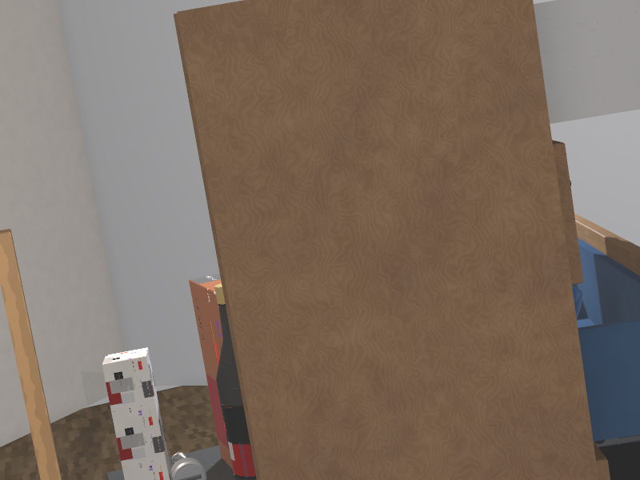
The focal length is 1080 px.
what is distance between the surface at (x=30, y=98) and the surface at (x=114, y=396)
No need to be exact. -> Roughly 179 inches.
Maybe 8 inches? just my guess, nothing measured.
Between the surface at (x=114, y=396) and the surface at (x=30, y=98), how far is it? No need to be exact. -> About 179 inches, straight-line.
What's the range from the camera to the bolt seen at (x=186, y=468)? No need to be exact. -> That's 46 inches.
